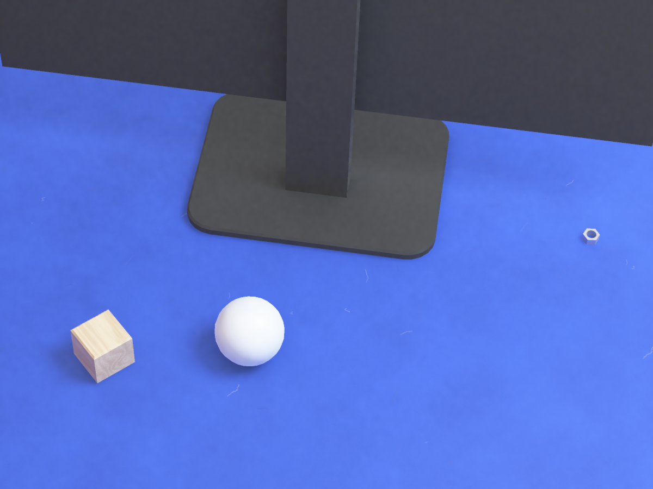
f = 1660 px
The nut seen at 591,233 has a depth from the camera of 4.8 feet.
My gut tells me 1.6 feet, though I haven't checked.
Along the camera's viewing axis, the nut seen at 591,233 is 4.8 feet out.
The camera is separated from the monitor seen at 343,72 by 4.4 feet.
